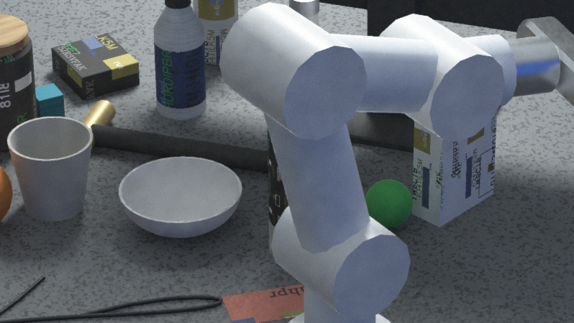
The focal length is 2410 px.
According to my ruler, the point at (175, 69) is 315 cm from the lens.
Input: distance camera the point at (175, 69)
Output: Based on your figure, 315 cm.
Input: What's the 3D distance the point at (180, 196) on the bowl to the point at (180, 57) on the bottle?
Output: I get 22 cm.
